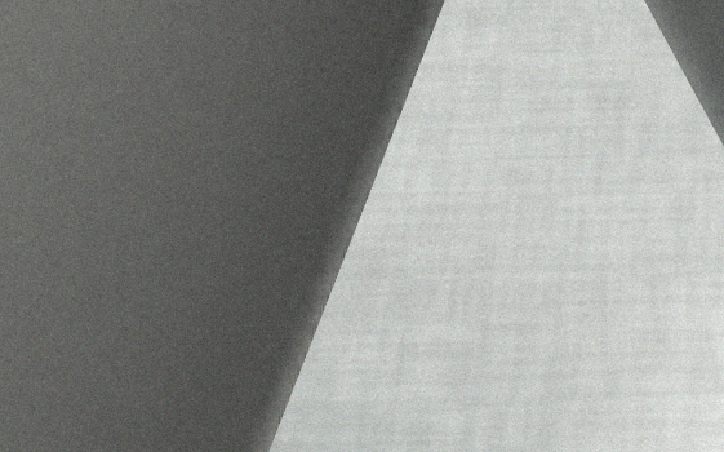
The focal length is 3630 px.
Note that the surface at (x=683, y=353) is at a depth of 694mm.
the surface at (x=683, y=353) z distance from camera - 694mm
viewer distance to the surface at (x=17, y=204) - 323mm
